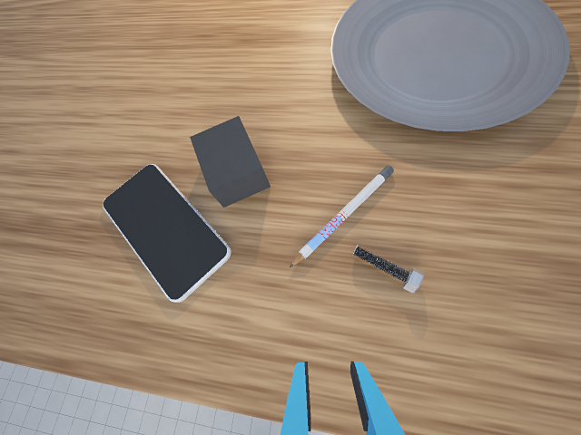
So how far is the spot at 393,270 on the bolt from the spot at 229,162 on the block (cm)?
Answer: 18.7 cm
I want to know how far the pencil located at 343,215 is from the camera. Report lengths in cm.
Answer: 28.7 cm
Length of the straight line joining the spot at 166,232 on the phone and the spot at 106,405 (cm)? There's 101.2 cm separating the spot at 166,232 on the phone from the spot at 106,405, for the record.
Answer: 101.2 cm
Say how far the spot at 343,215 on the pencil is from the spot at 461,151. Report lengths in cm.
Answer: 14.7 cm
